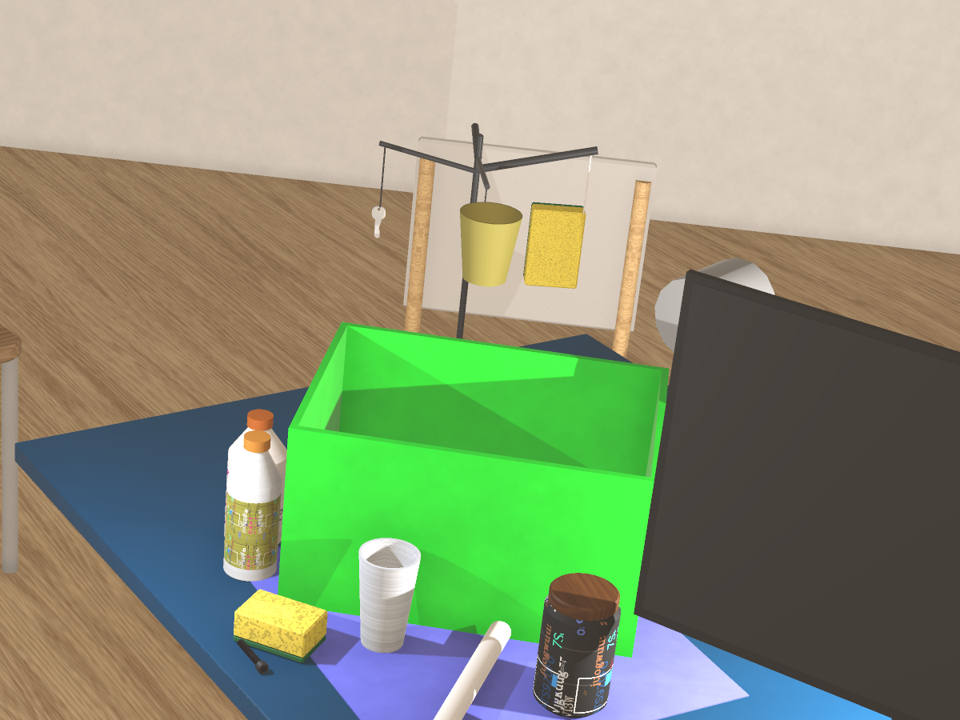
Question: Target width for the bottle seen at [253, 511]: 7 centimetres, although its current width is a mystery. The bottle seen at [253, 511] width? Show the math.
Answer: Distance from the camera ≈ 216.4 cm
Edges: (227, 504), (279, 507)
Apparent span = √((279 − 227)² + (507 − 504)²) = 52 px
Focal length ≈ 1920 px
True span = distance from the camera × apparent span ÷ focal length = 216.4 × 52 ÷ 1920 = 5.9 cm
